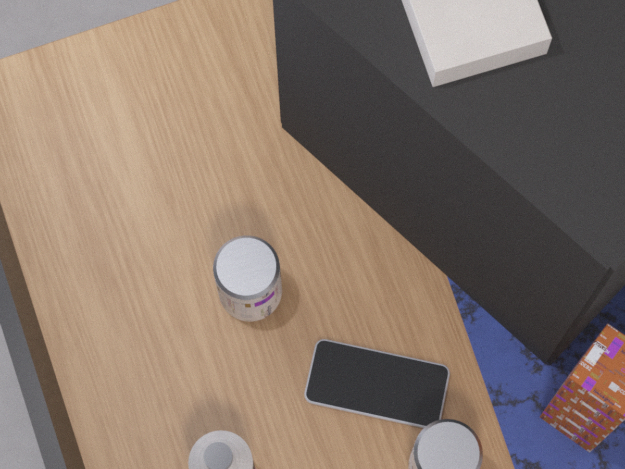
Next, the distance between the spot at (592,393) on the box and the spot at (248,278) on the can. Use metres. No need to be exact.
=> My estimate is 0.4 meters.
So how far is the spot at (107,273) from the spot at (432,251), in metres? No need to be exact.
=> approx 0.4 meters
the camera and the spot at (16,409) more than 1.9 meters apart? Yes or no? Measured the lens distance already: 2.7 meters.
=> Yes.
